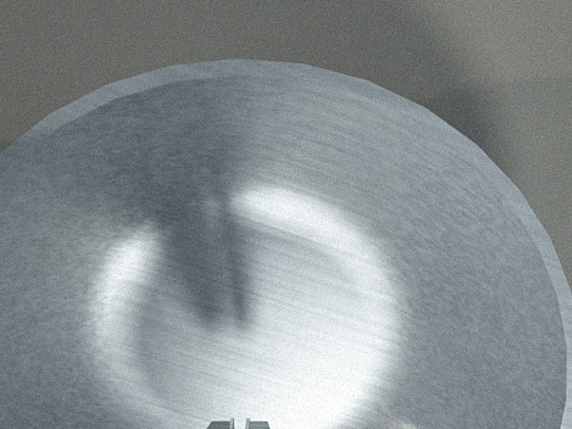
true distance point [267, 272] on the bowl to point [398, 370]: 4.6 centimetres
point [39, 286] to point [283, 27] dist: 8.8 centimetres
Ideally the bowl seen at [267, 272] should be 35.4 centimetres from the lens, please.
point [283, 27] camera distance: 13 centimetres
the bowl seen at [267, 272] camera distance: 13.8 centimetres
